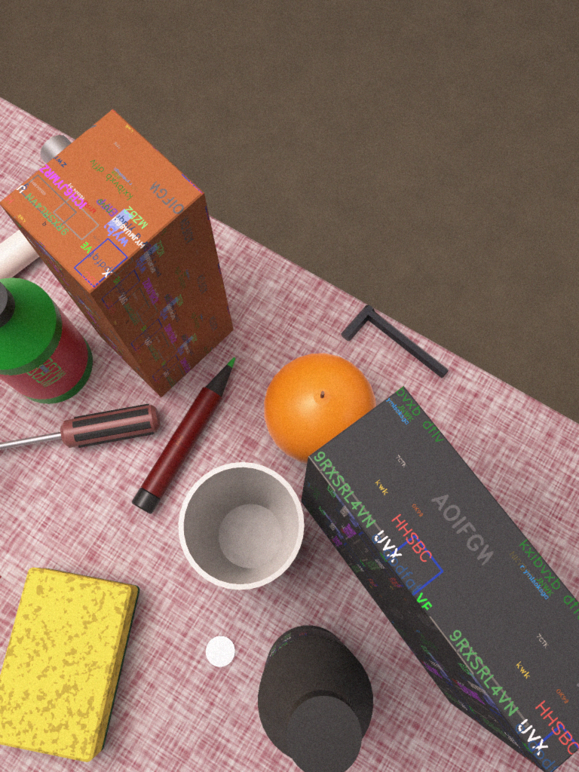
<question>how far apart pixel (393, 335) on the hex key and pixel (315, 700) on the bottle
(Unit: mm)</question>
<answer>329 millimeters</answer>
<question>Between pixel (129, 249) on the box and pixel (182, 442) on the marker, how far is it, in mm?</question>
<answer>204 millimeters</answer>
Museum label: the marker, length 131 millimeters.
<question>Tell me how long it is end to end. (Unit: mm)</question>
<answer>131 millimeters</answer>
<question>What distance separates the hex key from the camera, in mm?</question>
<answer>572 millimeters</answer>
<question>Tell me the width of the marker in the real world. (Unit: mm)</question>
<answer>17 millimeters</answer>
